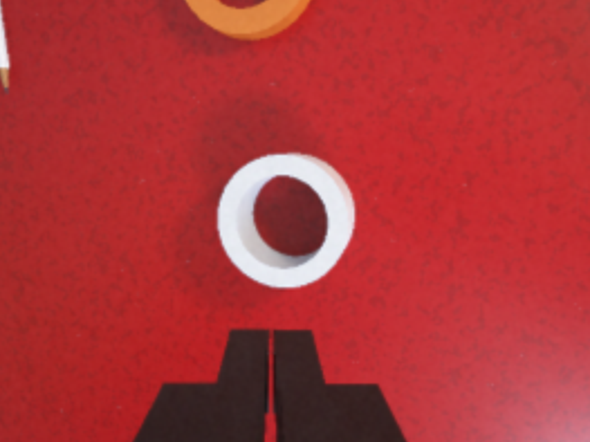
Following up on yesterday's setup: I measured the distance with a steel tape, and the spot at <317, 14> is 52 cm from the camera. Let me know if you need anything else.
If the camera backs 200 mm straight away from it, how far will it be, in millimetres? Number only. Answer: 720
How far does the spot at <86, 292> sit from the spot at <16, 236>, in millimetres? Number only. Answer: 115
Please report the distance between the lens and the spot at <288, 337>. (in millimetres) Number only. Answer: 174
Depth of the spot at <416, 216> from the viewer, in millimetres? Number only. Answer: 528
